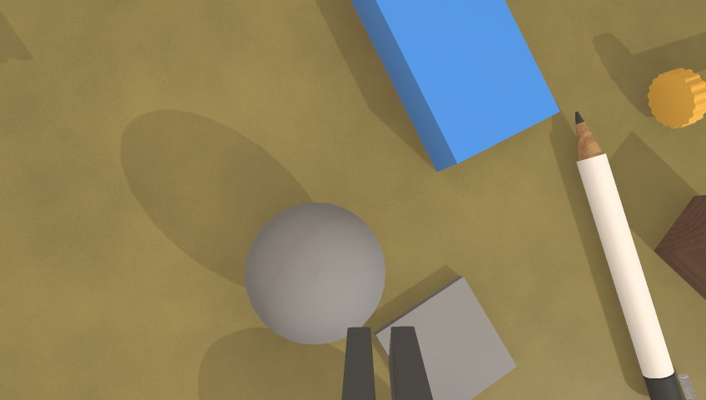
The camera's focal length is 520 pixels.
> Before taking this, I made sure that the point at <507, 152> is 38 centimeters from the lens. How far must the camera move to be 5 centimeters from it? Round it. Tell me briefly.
It works out to 33 centimeters.
